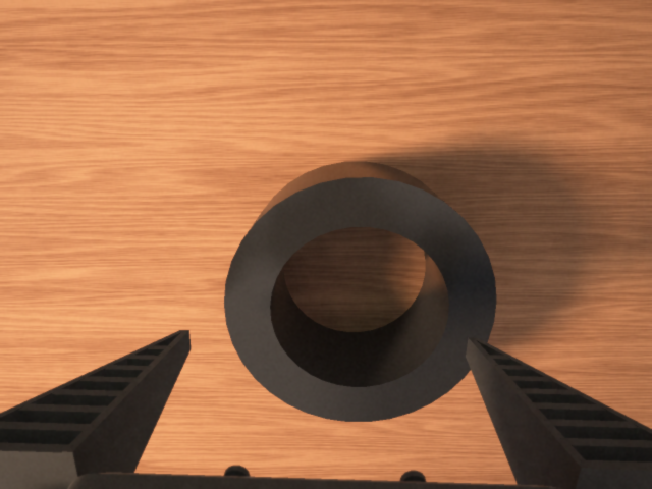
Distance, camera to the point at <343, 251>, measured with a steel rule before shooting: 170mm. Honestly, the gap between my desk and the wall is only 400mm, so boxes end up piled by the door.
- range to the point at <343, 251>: 170mm
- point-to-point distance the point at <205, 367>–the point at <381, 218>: 116mm
